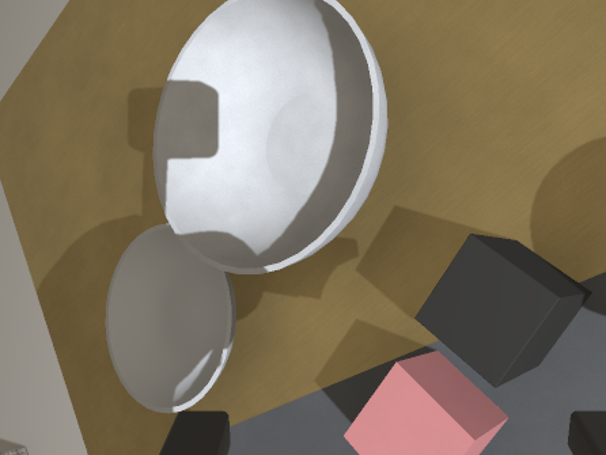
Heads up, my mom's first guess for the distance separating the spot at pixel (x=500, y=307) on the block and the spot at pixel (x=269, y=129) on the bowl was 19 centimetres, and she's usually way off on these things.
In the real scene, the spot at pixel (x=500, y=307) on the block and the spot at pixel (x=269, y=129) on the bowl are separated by 18.6 centimetres, point to point.
